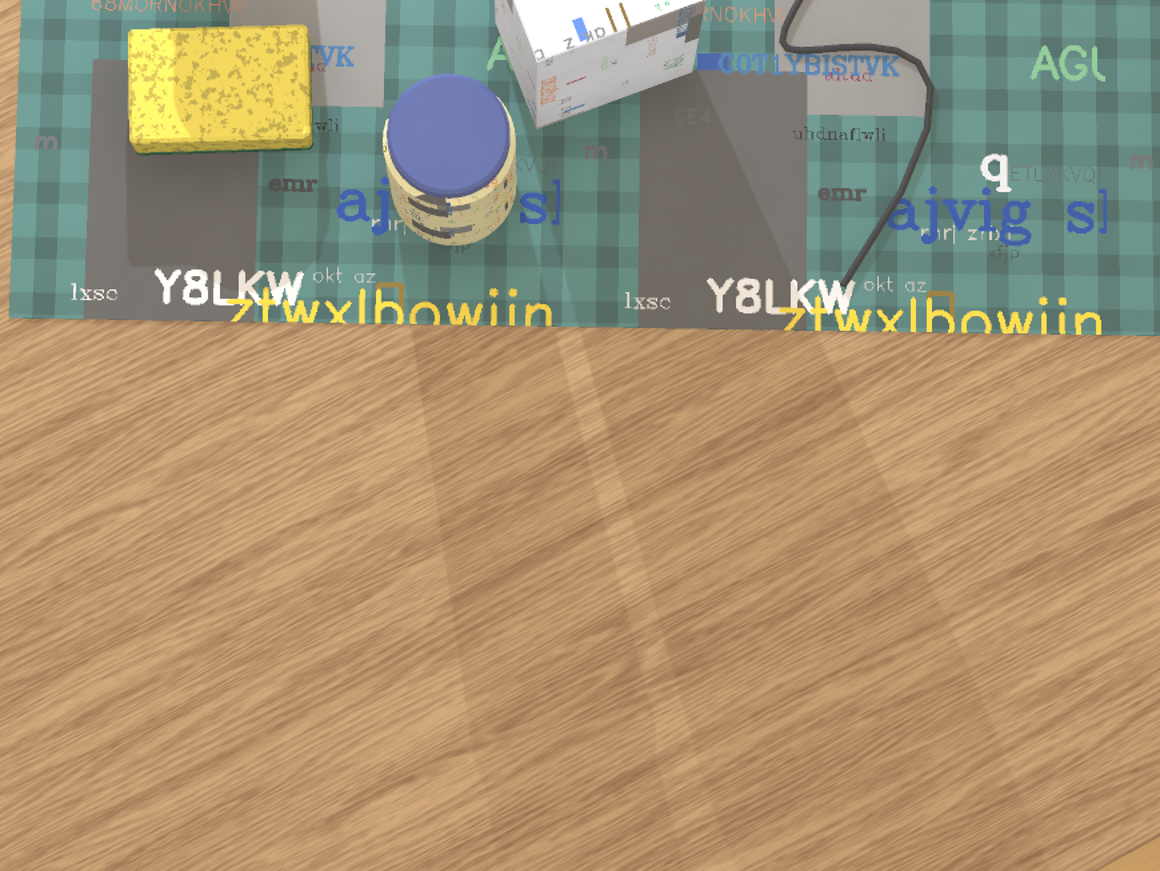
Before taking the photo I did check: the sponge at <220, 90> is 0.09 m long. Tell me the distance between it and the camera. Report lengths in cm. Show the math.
True size ≈ 9.0 cm (given)
Edges: (128, 92), (311, 87)
Size in pixels = sqrt((311 - 128)^2 + (92 - 87)^2) = 183 px
Focal length ≈ 3650 px
Distance from the camera = focal length * true size / size in pixels = 3650 * 9.0 / 183 = 179.5 cm
